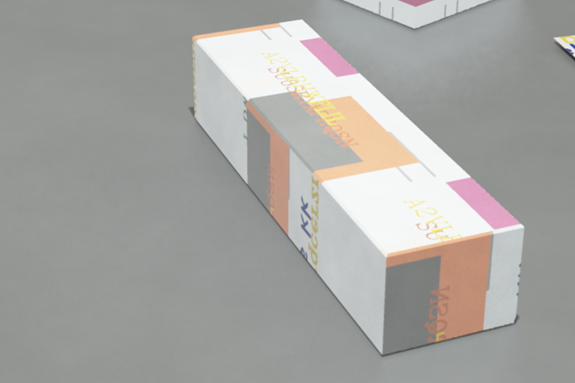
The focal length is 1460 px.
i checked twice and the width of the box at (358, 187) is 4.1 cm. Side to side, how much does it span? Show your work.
Physical span = 4.1 cm (your figure)
There's nothing to calculate: the width is 4.1 cm.
